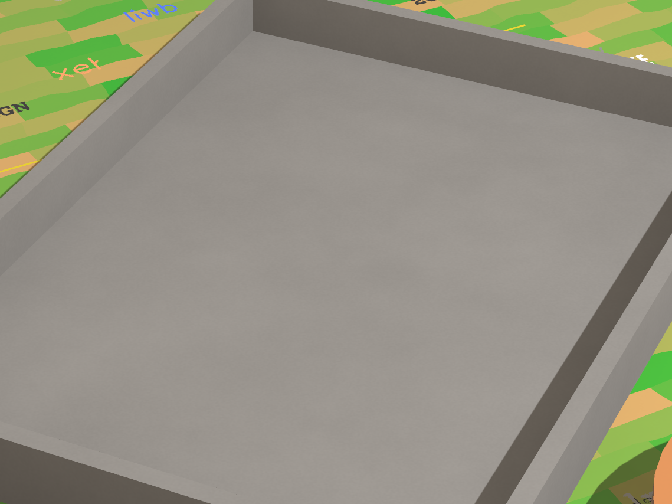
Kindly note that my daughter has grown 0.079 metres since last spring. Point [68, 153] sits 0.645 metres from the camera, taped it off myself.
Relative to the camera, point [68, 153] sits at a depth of 0.645 metres.
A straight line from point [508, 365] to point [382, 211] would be 0.079 metres long.
